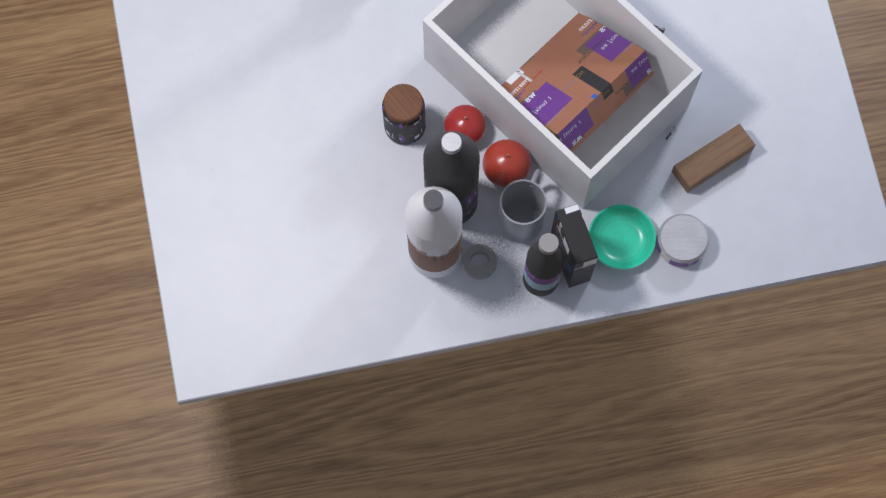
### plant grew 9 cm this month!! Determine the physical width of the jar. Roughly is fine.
7 cm

